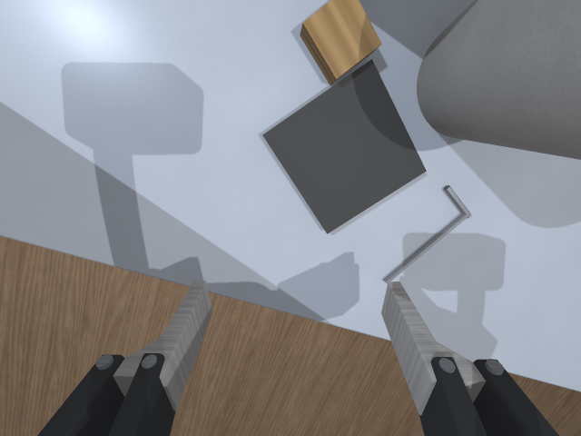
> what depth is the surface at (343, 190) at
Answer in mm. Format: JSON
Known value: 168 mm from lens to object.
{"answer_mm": 168}
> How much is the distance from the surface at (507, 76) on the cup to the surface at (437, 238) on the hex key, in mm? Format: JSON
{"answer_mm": 120}
